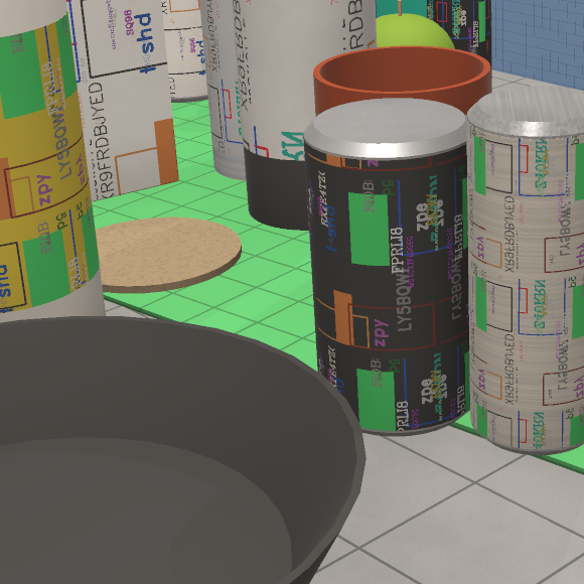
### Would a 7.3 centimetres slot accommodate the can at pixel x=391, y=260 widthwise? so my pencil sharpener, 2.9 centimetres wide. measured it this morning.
Yes.

